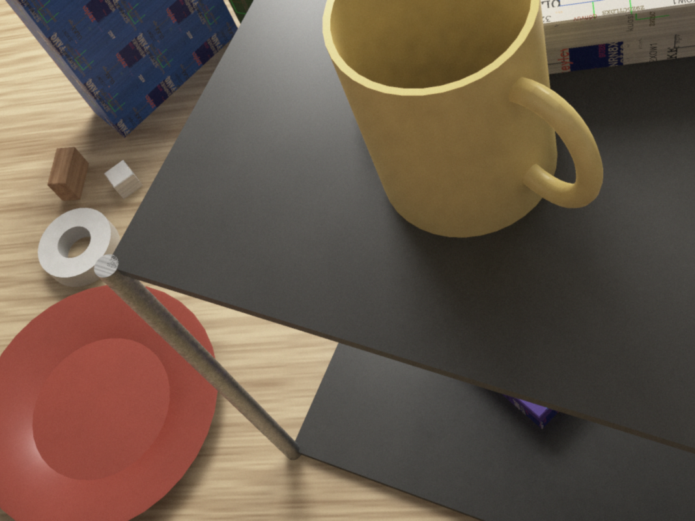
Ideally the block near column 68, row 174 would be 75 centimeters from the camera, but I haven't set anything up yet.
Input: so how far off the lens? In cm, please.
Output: 88.6 centimeters
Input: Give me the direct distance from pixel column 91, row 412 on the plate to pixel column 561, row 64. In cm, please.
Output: 50.8 centimeters
